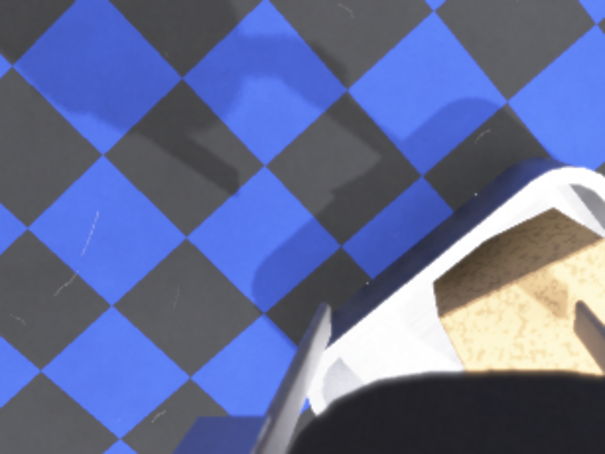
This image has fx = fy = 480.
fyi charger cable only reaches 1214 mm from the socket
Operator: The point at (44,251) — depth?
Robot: About 234 mm
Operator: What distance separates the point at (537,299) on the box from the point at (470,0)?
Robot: About 116 mm
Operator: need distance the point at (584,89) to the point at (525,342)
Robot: About 105 mm
